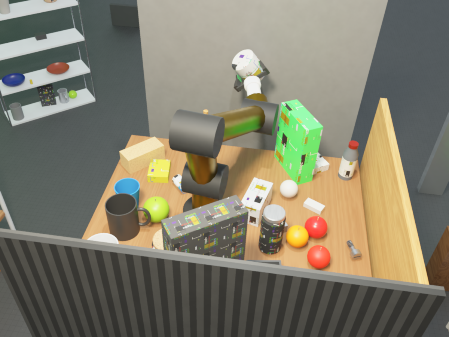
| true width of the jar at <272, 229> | 0.06 metres |
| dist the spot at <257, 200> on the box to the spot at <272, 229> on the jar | 0.15 metres |
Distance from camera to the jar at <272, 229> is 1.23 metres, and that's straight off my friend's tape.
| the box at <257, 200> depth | 1.36 metres |
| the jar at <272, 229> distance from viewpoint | 1.23 metres |
